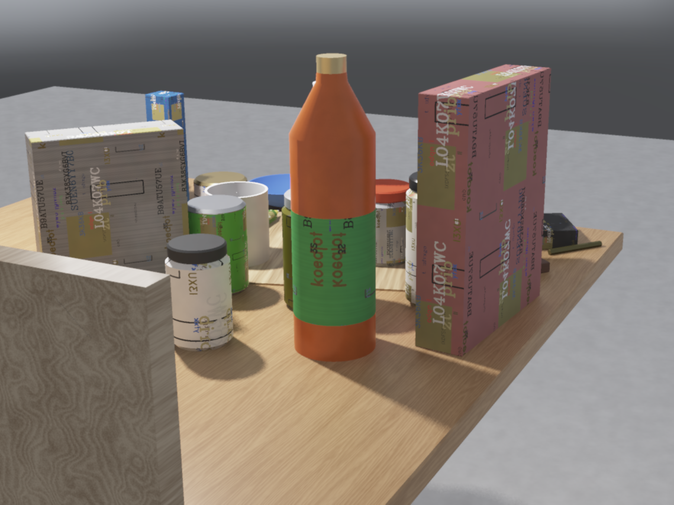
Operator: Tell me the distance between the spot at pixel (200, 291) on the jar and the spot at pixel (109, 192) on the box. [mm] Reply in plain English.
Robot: Between the spot at pixel (200, 291) on the jar and the spot at pixel (109, 192) on the box, the distance is 180 mm.
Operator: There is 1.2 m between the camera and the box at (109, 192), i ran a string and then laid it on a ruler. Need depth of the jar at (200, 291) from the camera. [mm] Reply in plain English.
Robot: The jar at (200, 291) sits 1114 mm from the camera.
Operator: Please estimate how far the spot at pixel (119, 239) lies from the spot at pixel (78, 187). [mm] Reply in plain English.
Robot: The 3D distance between the spot at pixel (119, 239) and the spot at pixel (78, 187) comes to 76 mm.
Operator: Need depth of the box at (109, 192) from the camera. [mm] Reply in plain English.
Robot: The z-distance from the camera to the box at (109, 192) is 1200 mm.
